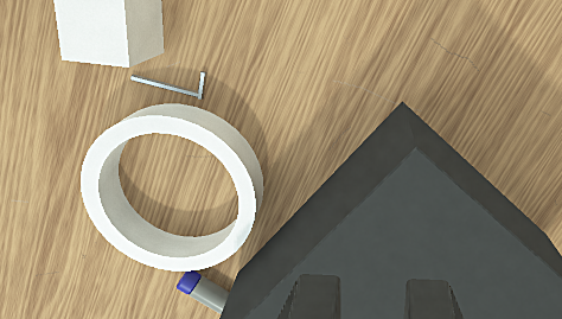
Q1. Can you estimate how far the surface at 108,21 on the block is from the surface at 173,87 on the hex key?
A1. 55 mm

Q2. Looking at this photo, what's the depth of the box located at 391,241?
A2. 211 mm

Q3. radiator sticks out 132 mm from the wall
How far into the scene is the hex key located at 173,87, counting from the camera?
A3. 279 mm

